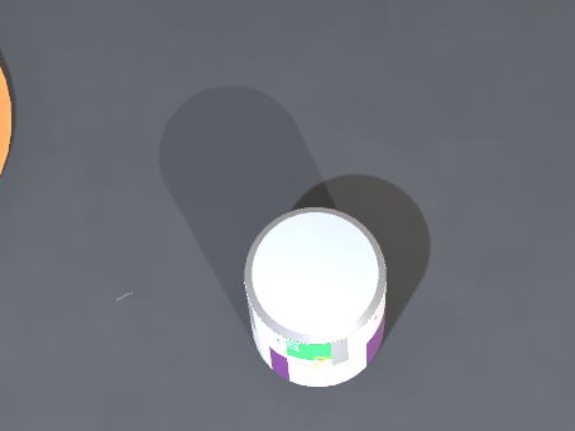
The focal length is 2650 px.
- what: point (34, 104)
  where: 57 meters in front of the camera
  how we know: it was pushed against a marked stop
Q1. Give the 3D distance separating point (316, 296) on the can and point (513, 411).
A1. 0.16 meters

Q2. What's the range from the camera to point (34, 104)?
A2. About 1.53 meters, going by the photo. Is 57 meters a typo?

